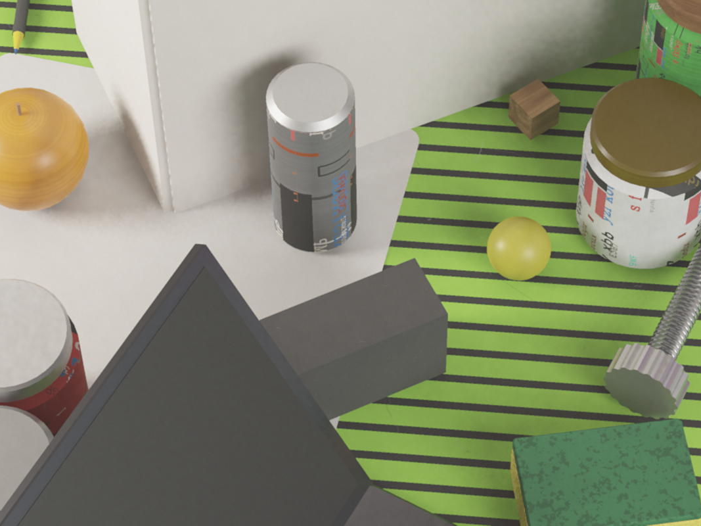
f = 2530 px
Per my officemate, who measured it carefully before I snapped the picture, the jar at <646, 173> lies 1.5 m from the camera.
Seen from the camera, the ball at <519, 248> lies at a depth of 1.55 m.
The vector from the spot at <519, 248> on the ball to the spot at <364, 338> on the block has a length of 0.13 m.
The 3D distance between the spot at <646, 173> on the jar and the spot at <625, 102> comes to 0.05 m.
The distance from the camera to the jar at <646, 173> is 1.5 m.
